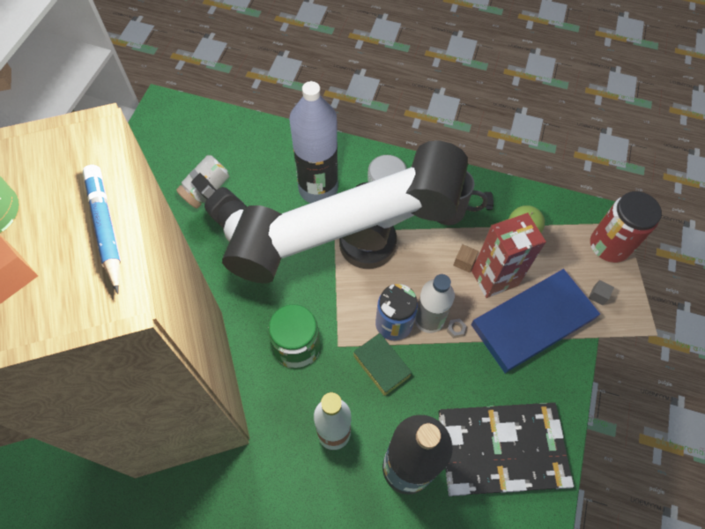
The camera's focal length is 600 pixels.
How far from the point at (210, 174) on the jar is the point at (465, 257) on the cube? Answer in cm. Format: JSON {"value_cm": 54}
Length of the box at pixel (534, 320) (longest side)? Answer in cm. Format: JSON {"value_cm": 23}
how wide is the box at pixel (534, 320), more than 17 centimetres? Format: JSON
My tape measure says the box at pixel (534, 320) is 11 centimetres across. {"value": false}
